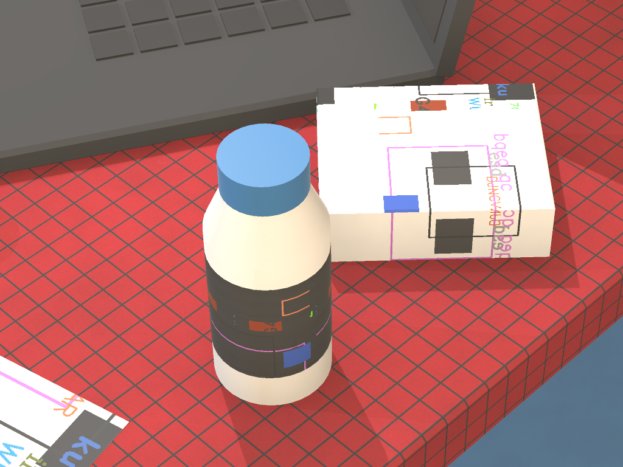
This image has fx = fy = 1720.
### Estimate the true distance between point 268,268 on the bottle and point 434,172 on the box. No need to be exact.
Around 12 cm

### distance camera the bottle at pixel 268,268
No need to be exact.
Around 56 cm

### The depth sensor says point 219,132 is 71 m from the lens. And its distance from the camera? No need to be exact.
That 71 m doesn't fit this picture. I'd estimate 71 cm.

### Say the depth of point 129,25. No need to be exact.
Around 74 cm

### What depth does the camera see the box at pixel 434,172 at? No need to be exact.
Around 65 cm

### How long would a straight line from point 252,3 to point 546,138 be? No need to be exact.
Around 14 cm

